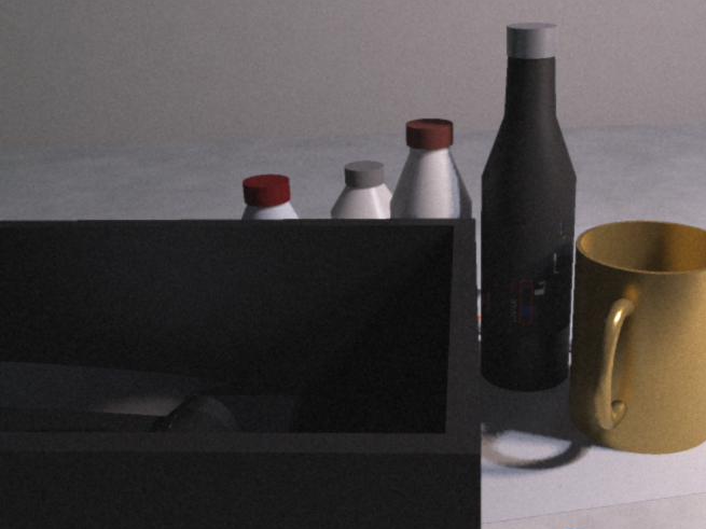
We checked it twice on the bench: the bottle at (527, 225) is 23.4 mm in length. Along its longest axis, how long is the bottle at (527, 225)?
23.4 mm can't be right. It looks like about 23.4 cm.
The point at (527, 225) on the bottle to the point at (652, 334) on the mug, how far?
approximately 10.5 cm
